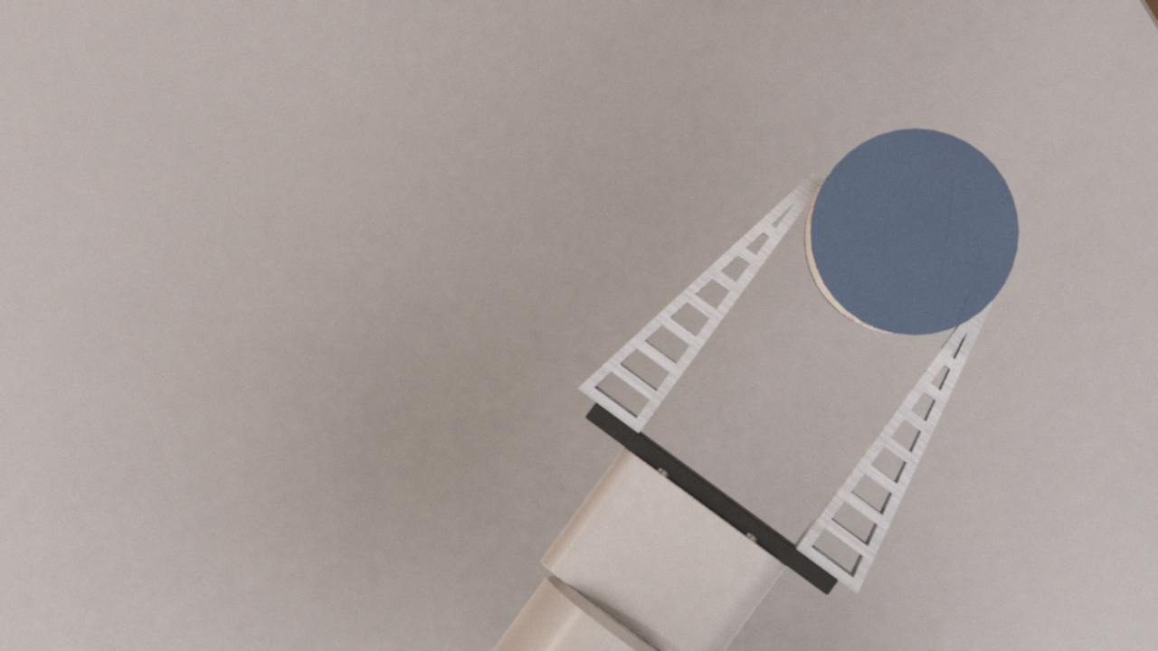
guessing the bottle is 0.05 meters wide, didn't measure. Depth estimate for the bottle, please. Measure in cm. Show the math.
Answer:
Actual span ≈ 6.2 cm
Opposite edges: (836, 310), (987, 159)
Span in pixels = √((987 - 836)² + (310 - 159)²) = 214 px
Focal length ≈ 3840 px
Distance = focal length · actual span / span in pixels = 3840 · 6.2 / 214 = 111.3 cm
